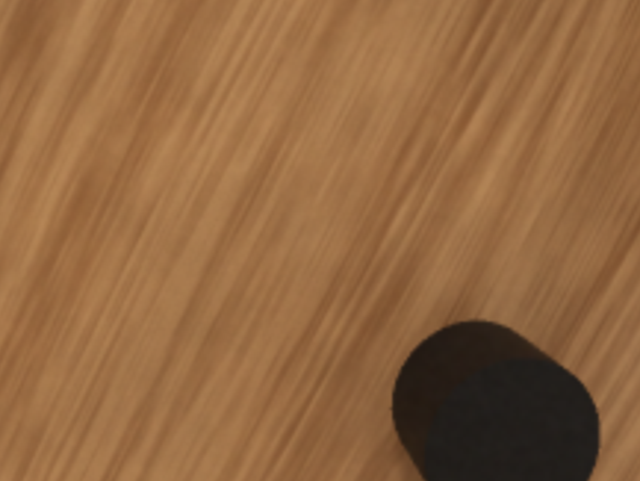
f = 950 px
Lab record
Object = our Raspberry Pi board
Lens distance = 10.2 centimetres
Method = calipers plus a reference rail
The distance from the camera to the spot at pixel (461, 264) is 30 centimetres.
